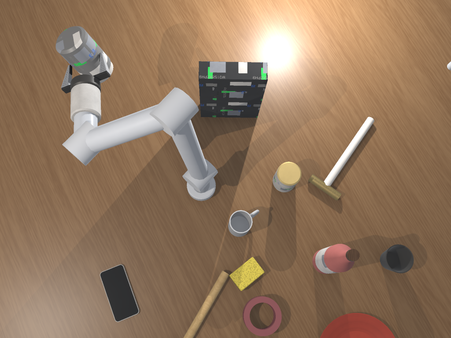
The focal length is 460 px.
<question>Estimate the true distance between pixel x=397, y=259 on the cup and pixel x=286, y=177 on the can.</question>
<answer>44 centimeters</answer>
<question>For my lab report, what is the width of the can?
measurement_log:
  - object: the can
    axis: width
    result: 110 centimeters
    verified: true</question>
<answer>About 7 centimeters, going by the photo. Is 110 centimeters a typo?</answer>
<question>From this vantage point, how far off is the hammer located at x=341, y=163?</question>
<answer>148 centimeters</answer>
